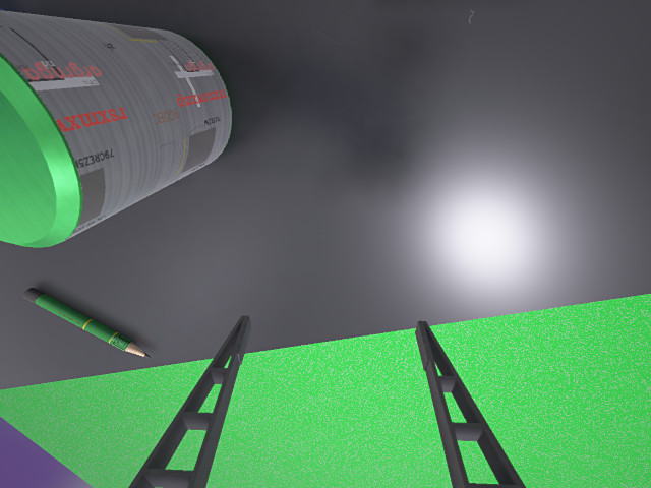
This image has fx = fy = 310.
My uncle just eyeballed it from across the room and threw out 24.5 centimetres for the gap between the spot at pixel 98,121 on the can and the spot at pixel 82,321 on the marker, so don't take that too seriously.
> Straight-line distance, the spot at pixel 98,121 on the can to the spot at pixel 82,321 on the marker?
29.5 centimetres
